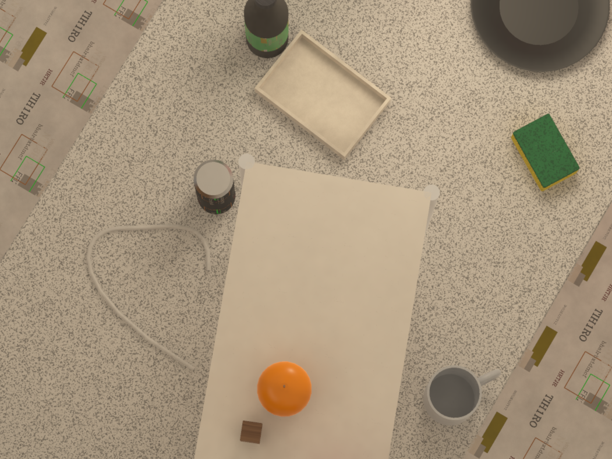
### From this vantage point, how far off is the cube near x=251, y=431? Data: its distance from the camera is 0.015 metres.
About 2.64 metres, going by the photo. Is 0.015 metres a typo?

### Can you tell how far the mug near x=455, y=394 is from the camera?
3.19 metres.

